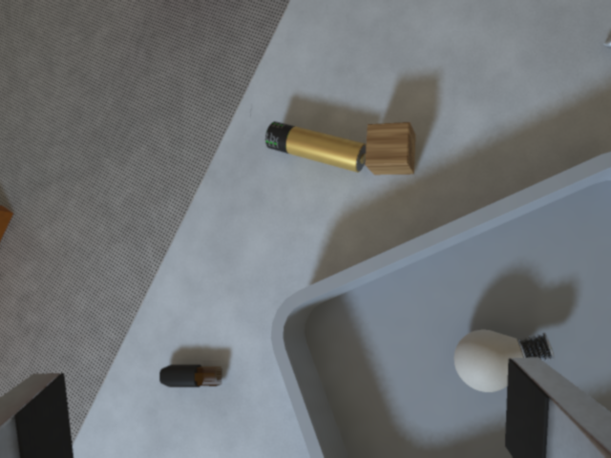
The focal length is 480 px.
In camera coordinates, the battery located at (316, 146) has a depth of 29.9 centimeters.
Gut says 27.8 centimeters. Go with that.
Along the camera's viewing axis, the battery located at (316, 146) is 29.9 centimeters out.
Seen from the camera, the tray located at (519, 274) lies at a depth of 26.1 centimeters.
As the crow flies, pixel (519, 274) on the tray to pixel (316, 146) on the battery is 13.9 centimeters.
